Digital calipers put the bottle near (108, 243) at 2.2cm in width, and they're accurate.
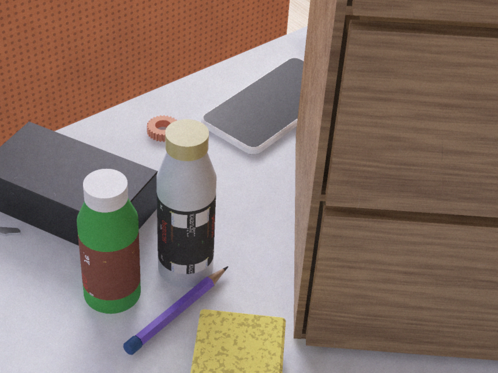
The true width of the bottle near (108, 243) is 2.2cm.
